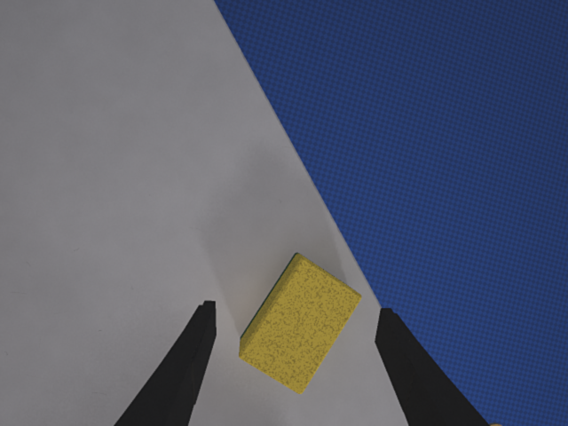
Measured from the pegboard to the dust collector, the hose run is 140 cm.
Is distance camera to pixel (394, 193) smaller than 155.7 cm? Yes.
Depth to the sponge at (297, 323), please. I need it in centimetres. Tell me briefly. 23 cm from the camera.
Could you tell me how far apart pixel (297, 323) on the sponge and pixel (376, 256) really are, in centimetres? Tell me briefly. ~92.3 cm
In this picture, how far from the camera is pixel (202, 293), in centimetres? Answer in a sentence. The camera is 25.6 cm from pixel (202, 293).
